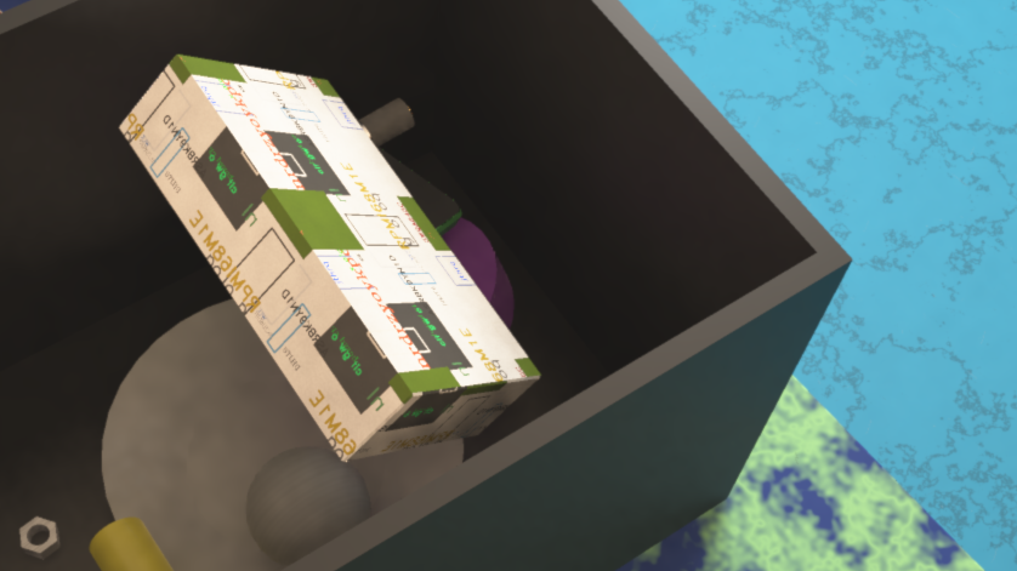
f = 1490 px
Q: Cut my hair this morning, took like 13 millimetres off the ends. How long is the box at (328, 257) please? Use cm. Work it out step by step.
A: Depth ≈ 56.4 cm
Edge pixels: (178, 55), (456, 438)
Size in the image = sqrt((456 - 178)^2 + (438 - 55)^2) = 473 px
Actual size = depth * size in the image / focal length = 56.4 * 473 / 1490 = 17.9 cm
